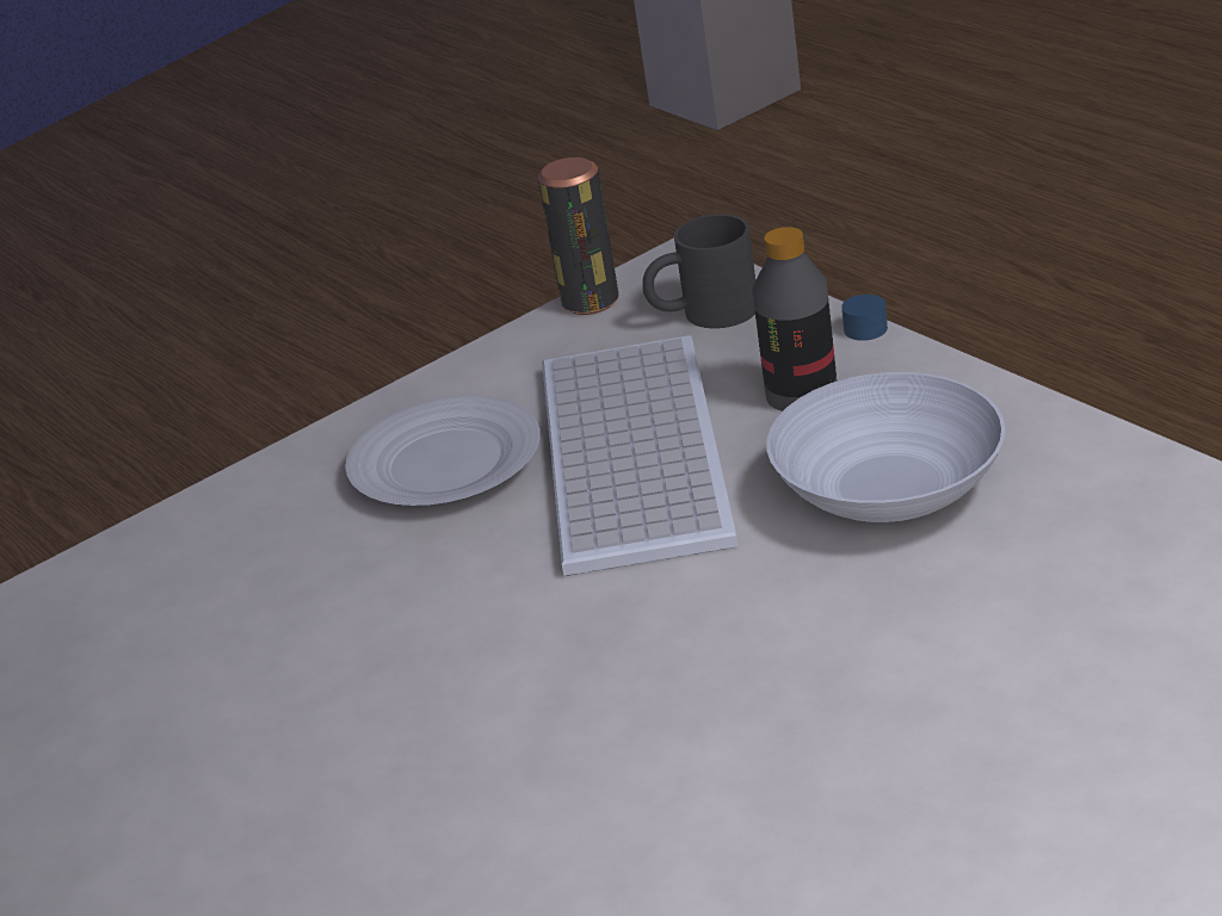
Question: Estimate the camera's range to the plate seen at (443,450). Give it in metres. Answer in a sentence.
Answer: The range from the camera to the plate seen at (443,450) is 1.67 m.

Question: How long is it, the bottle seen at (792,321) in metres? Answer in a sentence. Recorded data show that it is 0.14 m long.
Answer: Along its longest axis, the bottle seen at (792,321) measures 0.14 m.

